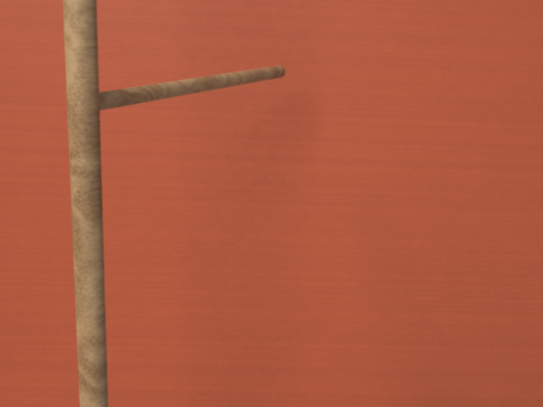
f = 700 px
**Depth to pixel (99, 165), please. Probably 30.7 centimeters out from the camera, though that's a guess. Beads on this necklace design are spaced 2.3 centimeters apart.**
about 26.3 centimeters

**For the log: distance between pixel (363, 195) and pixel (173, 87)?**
about 21.8 centimeters

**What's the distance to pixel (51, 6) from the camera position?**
about 45 centimeters

